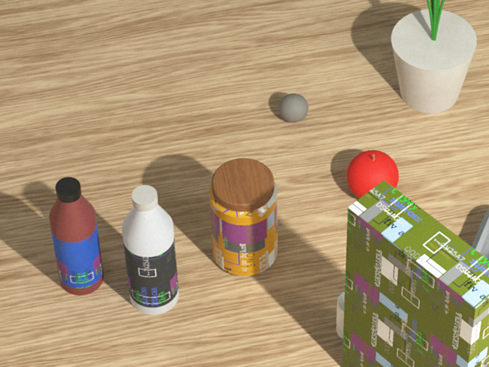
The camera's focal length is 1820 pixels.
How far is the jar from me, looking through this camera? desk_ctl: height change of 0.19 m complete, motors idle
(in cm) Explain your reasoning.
True span ≈ 8.1 cm
Opposite edges: (211, 218), (277, 215)
Span in the image = √((277 - 211)² + (218 - 215)²) = 66 px
Depth = focal length · true span / span in the image = 1820 · 8.1 / 66 = 223.4 cm
